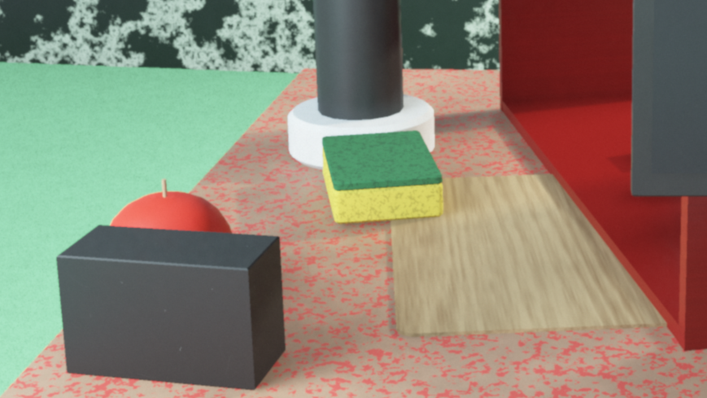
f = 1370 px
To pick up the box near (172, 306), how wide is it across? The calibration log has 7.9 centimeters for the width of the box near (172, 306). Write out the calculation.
True size ≈ 7.9 cm (as stated)
There's nothing to calculate: the width is 7.9 cm.
